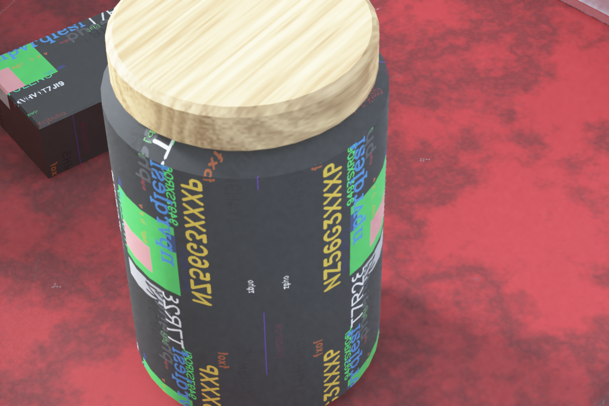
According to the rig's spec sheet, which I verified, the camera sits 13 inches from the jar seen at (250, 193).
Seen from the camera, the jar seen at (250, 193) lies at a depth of 13 inches.
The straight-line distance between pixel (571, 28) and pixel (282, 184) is 9.5 inches.
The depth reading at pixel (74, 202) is 18.4 inches.
